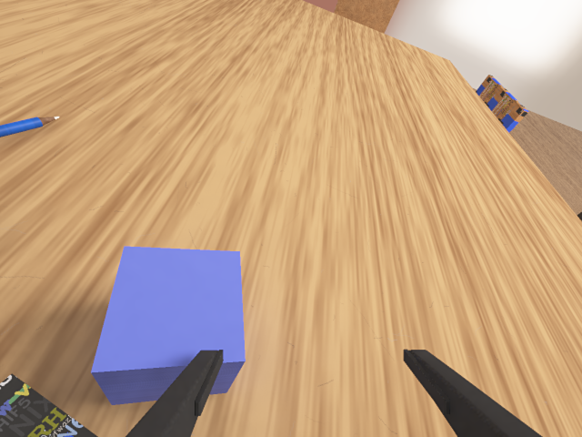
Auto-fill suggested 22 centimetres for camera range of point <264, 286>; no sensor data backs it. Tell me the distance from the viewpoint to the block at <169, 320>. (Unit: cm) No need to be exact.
Roughly 12 centimetres.
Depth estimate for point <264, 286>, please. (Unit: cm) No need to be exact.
About 20 centimetres.
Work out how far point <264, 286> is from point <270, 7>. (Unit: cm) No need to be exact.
approx 74 centimetres
